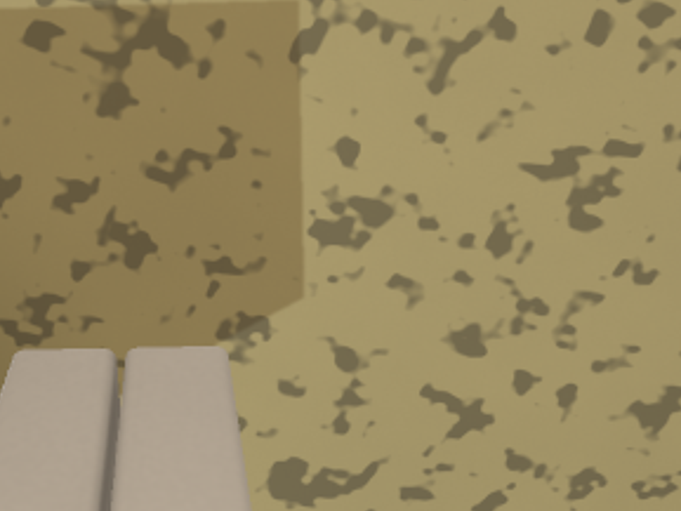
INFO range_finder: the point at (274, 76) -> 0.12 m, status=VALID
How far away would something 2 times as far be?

0.24 m

